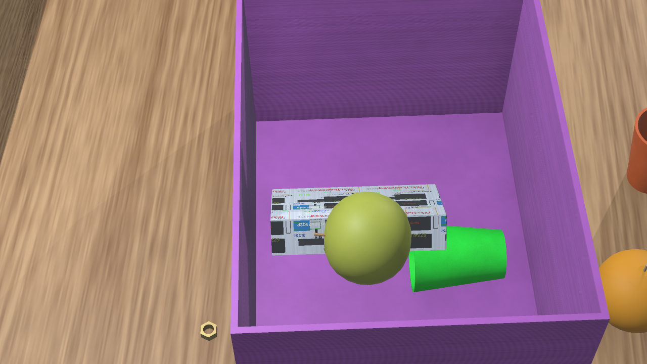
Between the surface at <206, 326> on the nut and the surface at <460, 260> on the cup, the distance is 27 centimeters.
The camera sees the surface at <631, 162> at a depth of 116 centimeters.
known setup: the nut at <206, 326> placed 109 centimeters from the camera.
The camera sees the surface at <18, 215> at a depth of 118 centimeters.
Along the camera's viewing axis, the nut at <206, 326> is 109 centimeters out.
